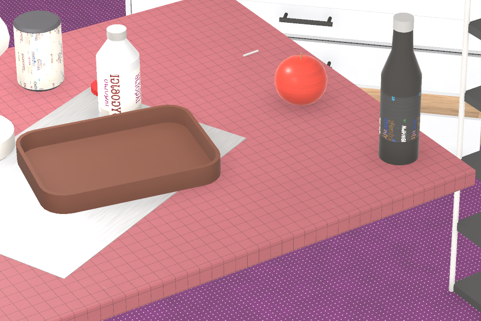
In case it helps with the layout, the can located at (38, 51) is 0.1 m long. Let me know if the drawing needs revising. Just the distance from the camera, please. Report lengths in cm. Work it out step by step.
Real size ~ 10.0 cm (your figure)
Endpoints: (36, 10), (41, 91)
Apparent size = sqrt((41 - 36)**2 + (91 - 10)**2) = 81 px
Focal length ~ 1900 px
Distance from the camera = focal length * real size / apparent size = 1900 * 10.0 / 81 = 234.6 cm
